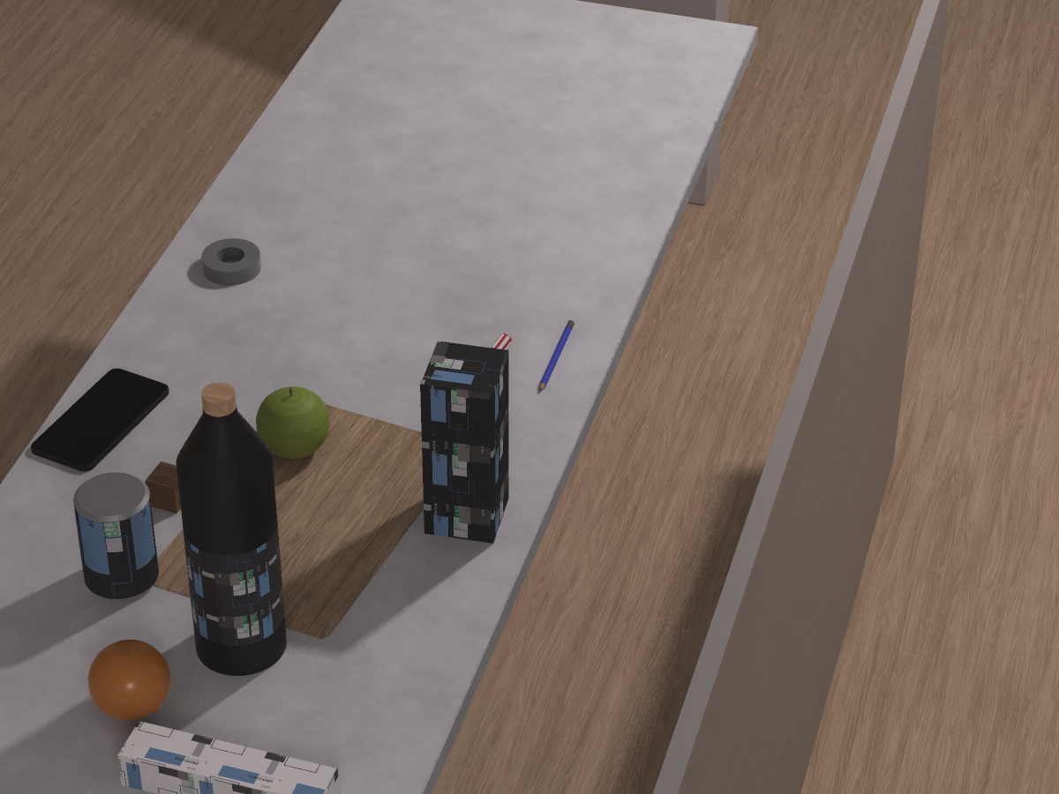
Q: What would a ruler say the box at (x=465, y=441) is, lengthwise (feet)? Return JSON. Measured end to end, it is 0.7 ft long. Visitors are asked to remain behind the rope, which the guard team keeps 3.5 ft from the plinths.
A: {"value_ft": 0.7}
